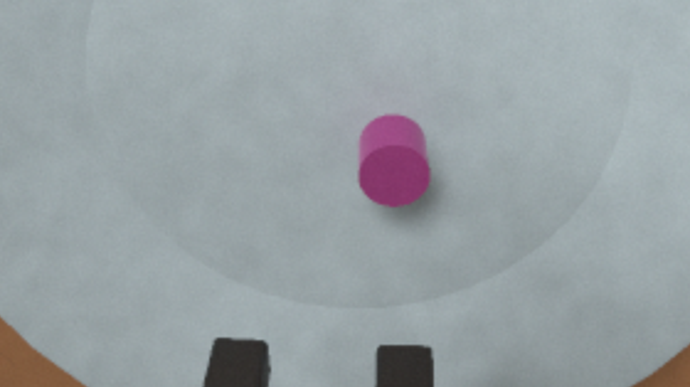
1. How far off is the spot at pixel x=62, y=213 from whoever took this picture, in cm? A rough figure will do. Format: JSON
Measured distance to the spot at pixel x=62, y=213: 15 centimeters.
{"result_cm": 15}
